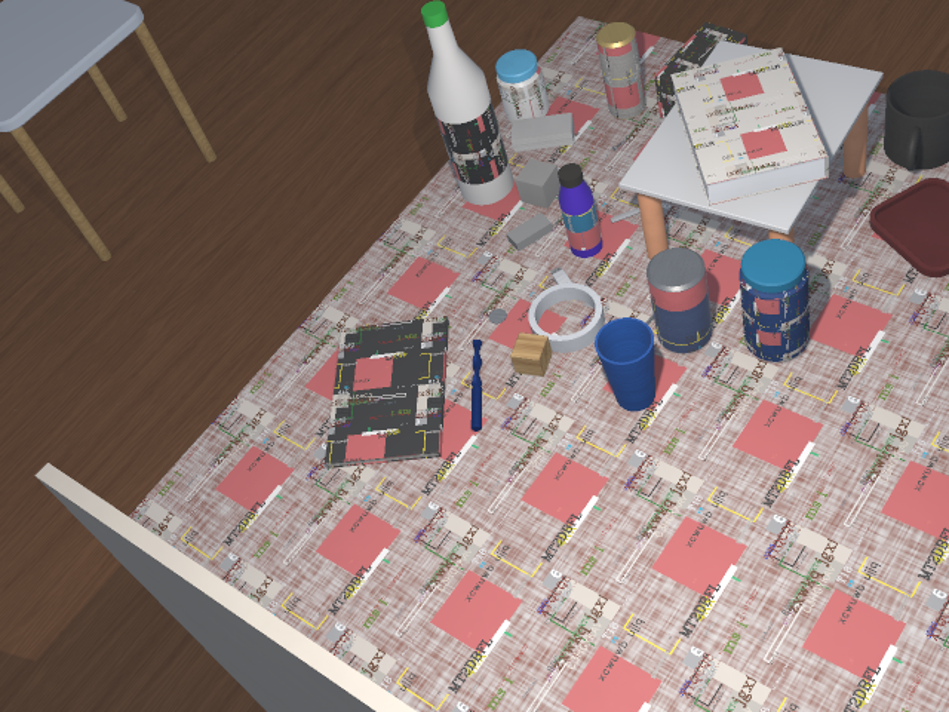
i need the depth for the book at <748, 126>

1.36 meters

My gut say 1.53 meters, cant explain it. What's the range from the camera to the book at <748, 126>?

1.36 meters

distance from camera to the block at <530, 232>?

1.56 meters

